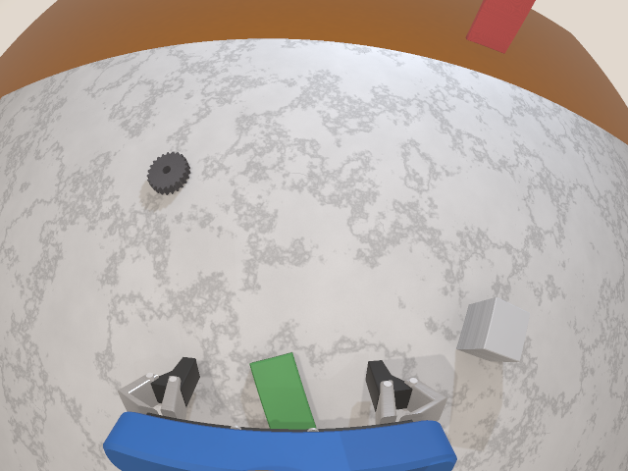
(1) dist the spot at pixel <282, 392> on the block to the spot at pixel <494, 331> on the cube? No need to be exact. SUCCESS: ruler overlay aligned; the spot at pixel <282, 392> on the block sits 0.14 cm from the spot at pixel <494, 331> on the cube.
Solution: That 0.14 cm doesn't fit this picture. I'd estimate 0.14 m.
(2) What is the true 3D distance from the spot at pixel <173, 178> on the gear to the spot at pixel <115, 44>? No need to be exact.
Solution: Roughly 2.23 m in a straight line.
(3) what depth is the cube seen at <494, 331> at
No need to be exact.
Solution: Estimated at 0.15 m.
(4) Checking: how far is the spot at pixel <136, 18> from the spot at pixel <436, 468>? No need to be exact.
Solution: Roughly 2.8 m in a straight line.
